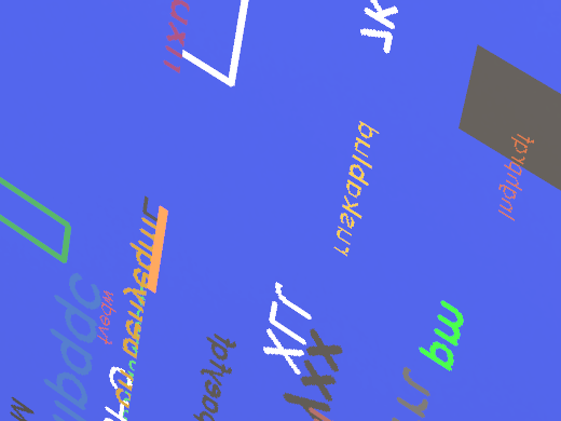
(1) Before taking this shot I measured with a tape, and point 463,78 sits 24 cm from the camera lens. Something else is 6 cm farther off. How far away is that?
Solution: 30 cm
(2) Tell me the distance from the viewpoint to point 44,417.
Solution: Around 29.4 cm
